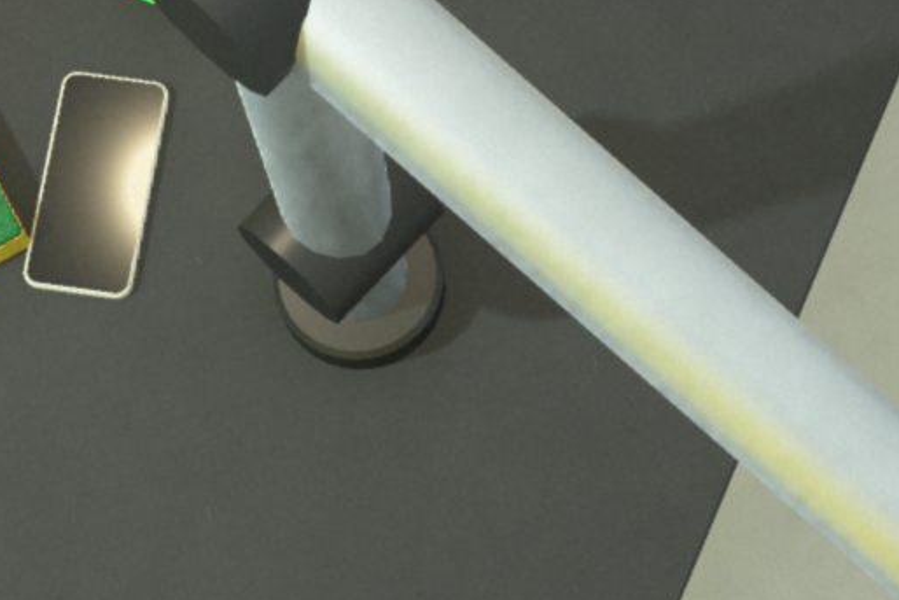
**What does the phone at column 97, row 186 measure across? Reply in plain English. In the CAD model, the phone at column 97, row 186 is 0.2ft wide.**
In reality, the phone at column 97, row 186 is 0.2ft wide.

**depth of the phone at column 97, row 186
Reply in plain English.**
The phone at column 97, row 186 sits 4.7ft from the camera.

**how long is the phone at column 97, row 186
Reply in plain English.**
Along its longest axis, the phone at column 97, row 186 measures 0.4ft.

